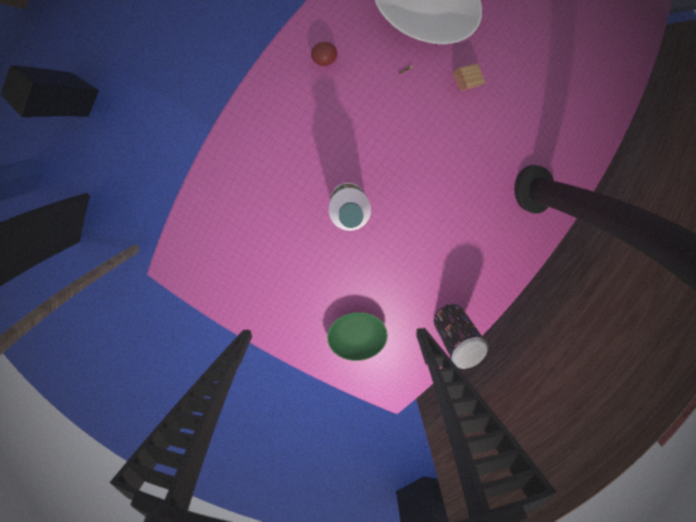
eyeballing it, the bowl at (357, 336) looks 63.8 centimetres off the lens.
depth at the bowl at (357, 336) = 55 centimetres
